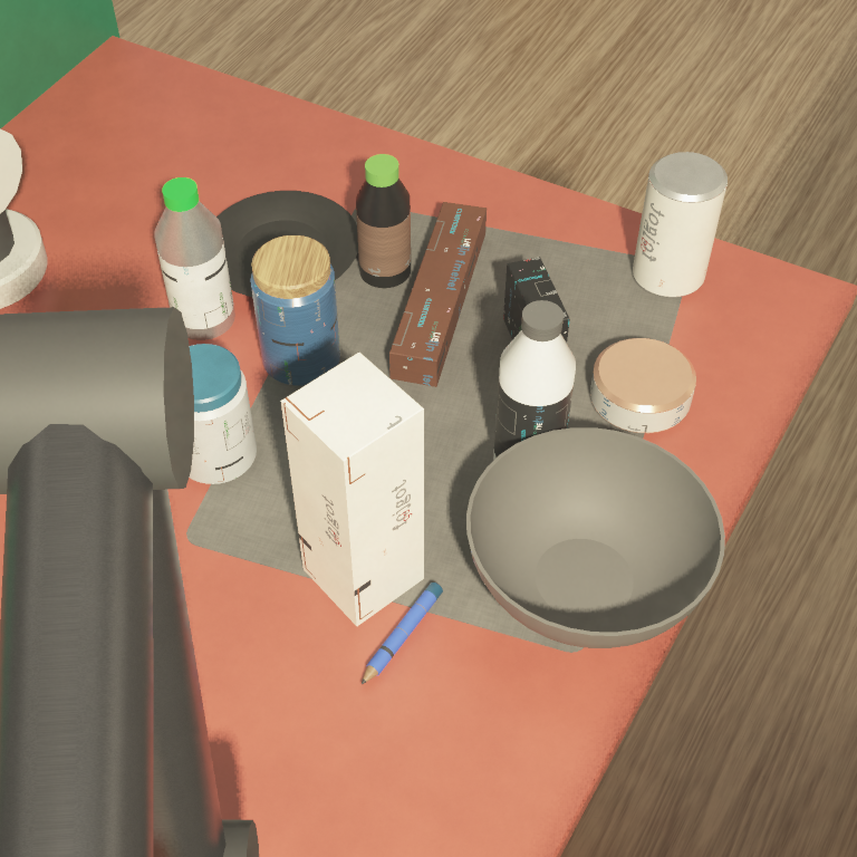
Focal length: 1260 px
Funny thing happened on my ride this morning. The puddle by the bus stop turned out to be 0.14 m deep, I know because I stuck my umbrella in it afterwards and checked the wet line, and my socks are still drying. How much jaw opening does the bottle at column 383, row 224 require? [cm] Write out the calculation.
Distance from the camera ≈ 115.3 cm
Edges: (357, 220), (410, 220)
Size in pixels = 410 - 357 = 53 px
Actual size = distance from the camera * size in pixels / focal length = 115.3 * 53 / 1260 = 4.8 cm
